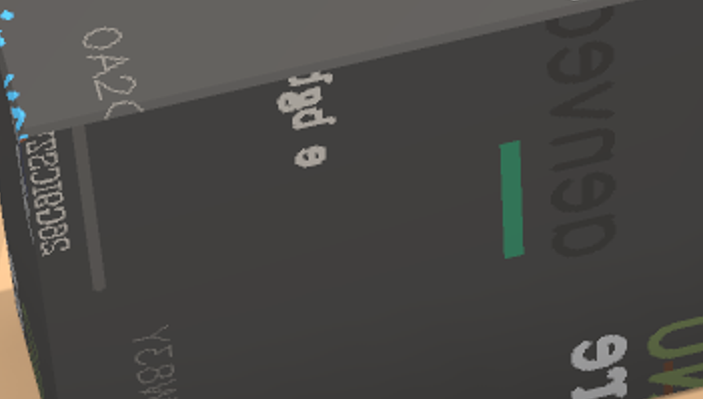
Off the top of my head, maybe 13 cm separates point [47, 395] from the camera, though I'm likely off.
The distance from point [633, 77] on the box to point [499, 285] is 4 cm.
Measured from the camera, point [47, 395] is 76 cm away.
